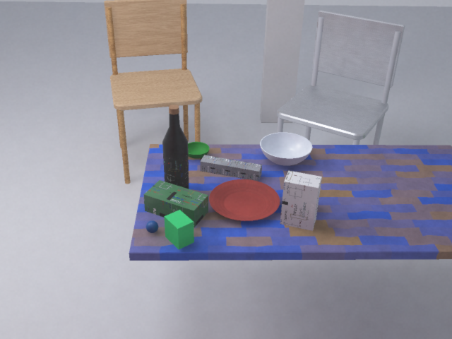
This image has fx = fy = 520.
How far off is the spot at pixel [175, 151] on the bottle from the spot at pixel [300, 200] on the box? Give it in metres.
0.39 m

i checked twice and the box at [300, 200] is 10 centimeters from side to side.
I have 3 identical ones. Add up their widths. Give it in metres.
0.3 m

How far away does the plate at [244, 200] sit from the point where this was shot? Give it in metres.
1.62 m

